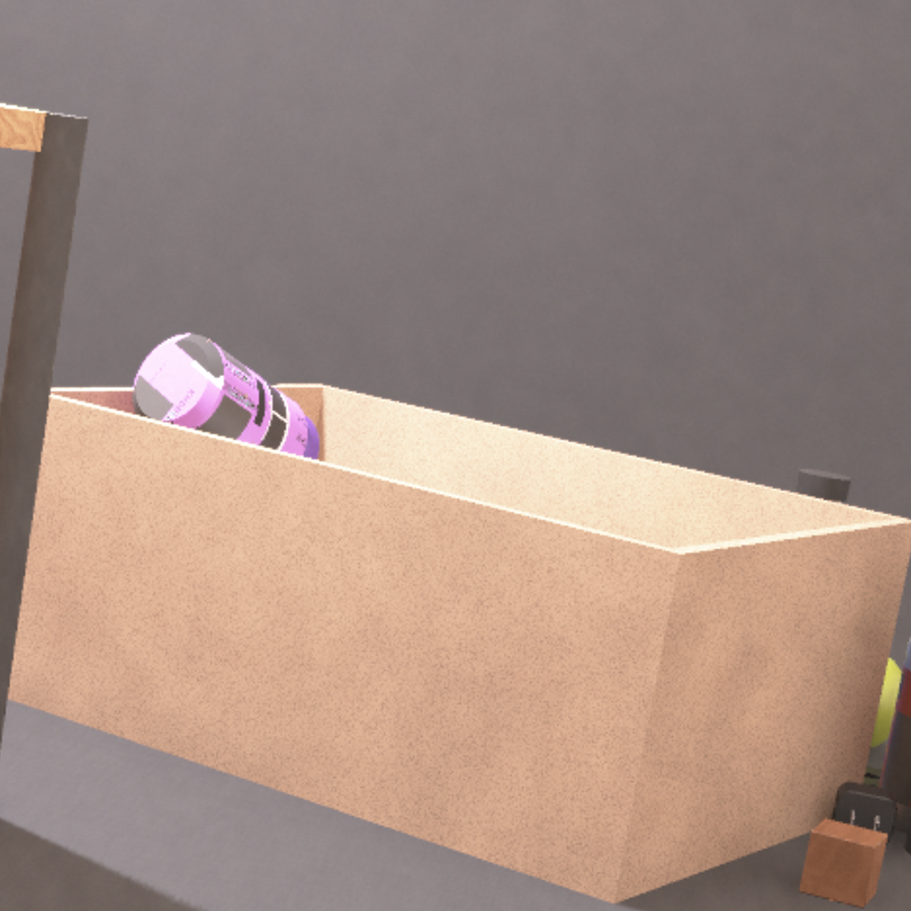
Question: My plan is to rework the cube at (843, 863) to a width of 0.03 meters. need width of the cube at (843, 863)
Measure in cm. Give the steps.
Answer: Depth: about 130.0 cm
Edges: (807, 854), (879, 872)
Size in the image = sqrt((879 - 807)^2 + (872 - 854)^2) = 74 px
Focal length: about 2630 px
Physical size = depth * size in the image / focal length = 130.0 * 74 / 2630 = 3.7 cm
